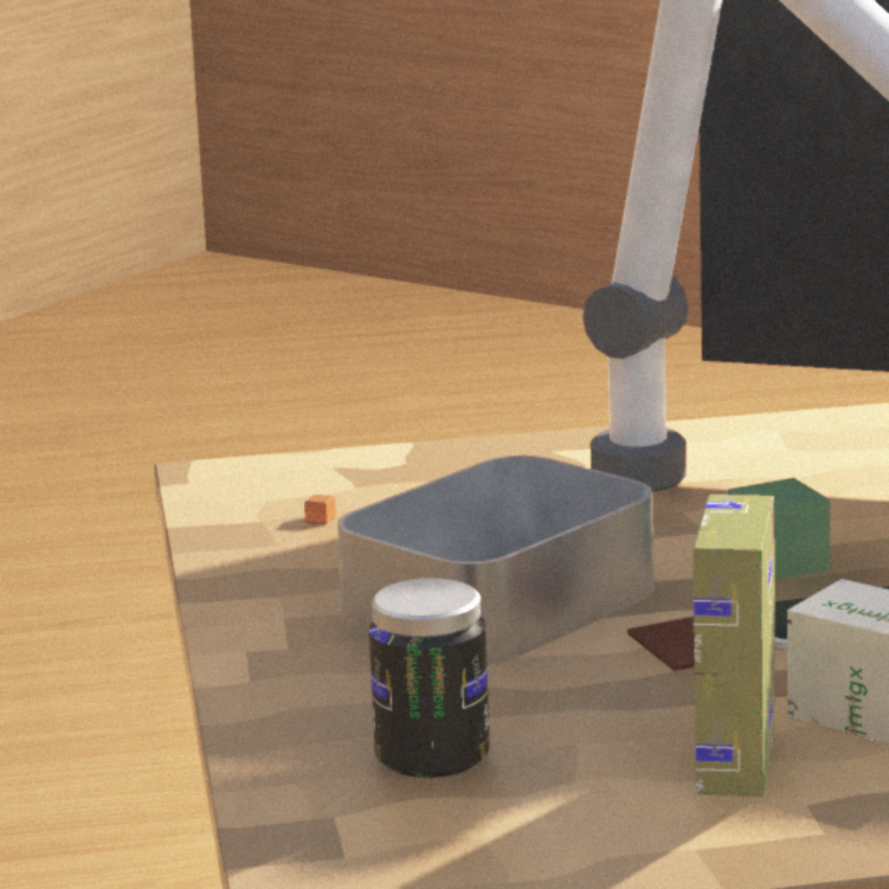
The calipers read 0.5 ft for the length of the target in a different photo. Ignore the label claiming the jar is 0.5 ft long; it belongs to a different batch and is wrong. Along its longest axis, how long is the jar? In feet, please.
0.4
